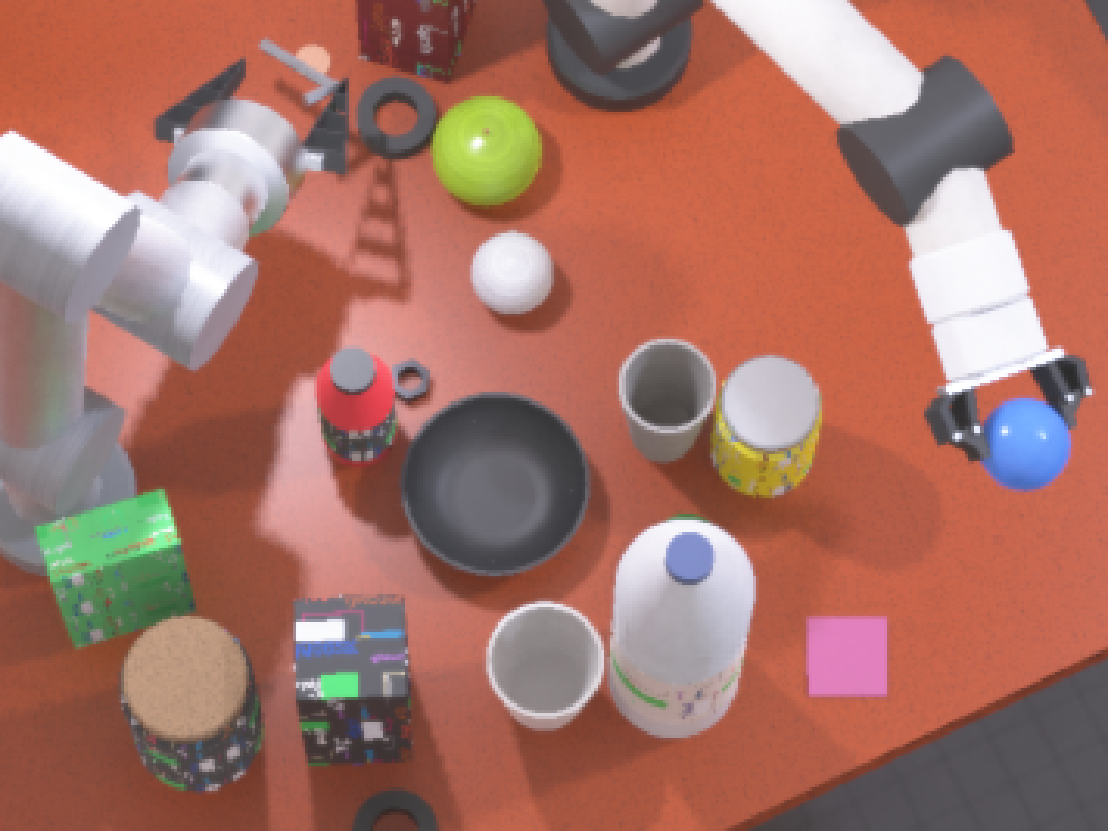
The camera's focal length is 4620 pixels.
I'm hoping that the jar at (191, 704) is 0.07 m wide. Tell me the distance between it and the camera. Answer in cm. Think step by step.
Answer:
Physical span ≈ 8.1 cm
Edges: (131, 724), (252, 683)
Span in the image = √((252 − 131)² + (724 − 683)²) = 128 px
Depth = focal length × physical span / span in the image = 4620 × 8.1 / 128 = 292.4 cm
